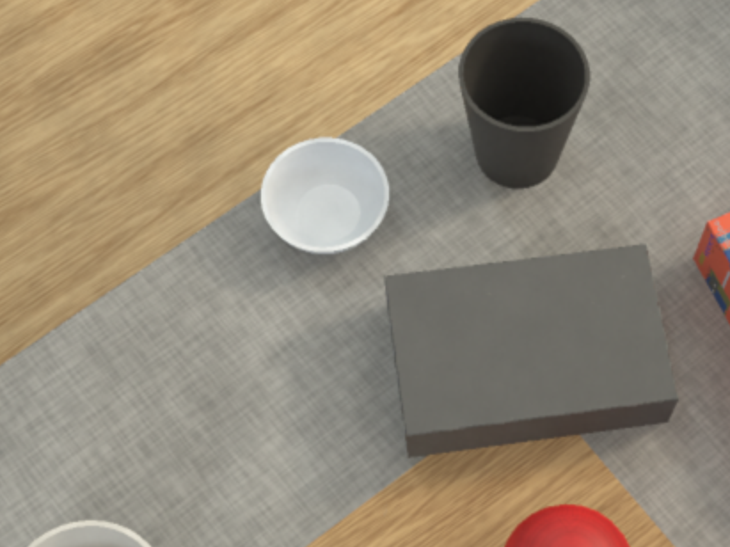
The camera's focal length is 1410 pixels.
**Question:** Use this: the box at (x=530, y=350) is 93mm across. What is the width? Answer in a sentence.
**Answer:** No need to estimate: it's 93mm.

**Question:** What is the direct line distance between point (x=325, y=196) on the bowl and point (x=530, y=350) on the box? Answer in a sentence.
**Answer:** I get 155mm.

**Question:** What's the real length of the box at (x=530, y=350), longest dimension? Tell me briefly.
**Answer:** 137mm end to end.

